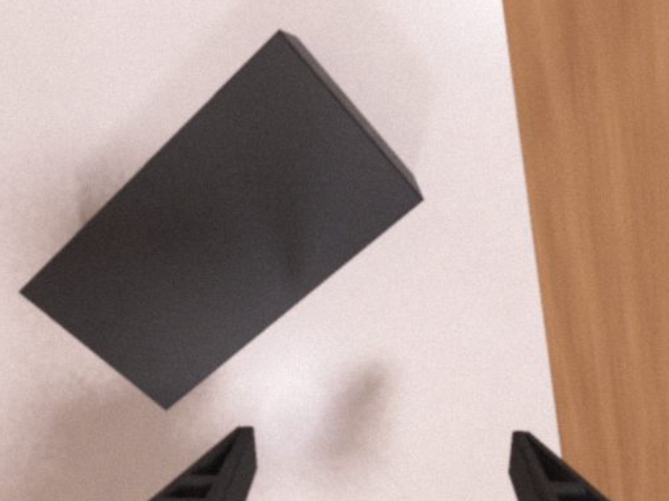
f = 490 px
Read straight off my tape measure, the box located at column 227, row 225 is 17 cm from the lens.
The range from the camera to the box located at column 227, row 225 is 17 cm.
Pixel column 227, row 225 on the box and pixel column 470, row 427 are 16 cm apart.
